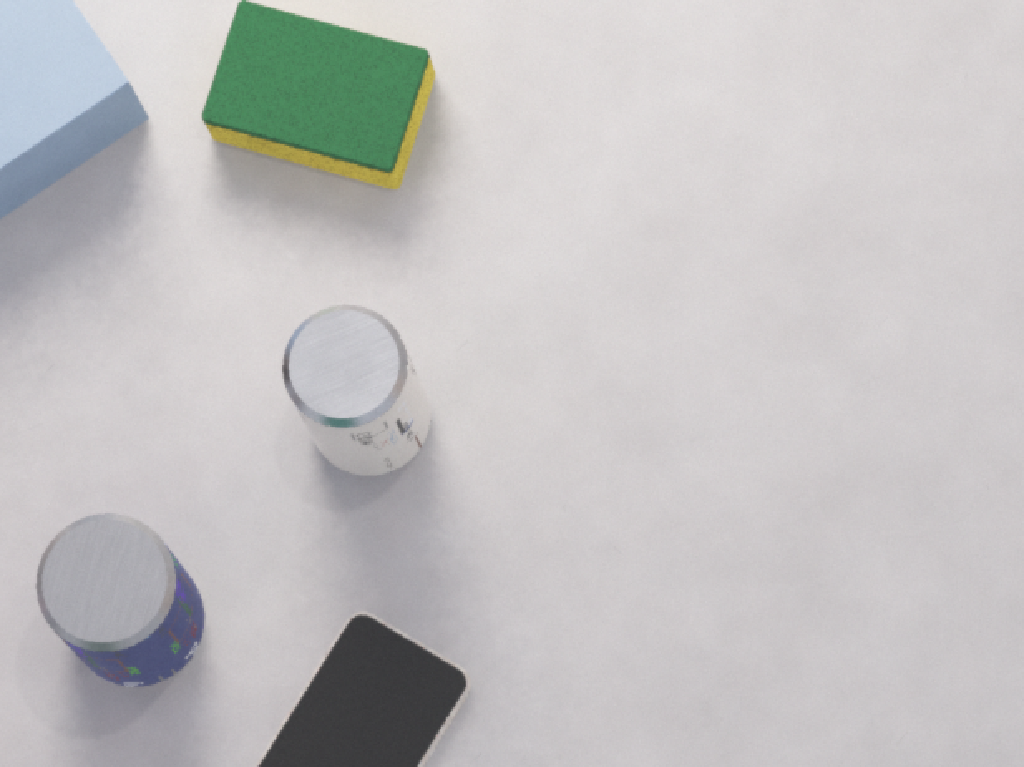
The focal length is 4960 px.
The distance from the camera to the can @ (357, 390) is 2.58 metres.
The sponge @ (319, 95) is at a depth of 2.7 metres.
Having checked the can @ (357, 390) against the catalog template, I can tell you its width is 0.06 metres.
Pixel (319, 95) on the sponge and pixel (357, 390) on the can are 0.19 metres apart.
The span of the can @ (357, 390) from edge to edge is 0.06 metres.
